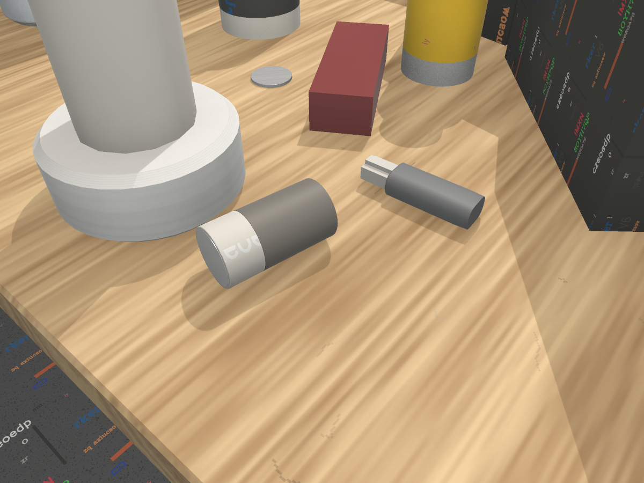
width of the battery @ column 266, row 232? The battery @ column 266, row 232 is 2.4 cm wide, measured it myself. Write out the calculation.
Physical size = 2.4 cm (your figure)
No estimate is needed, so the answer is 2.4 cm.
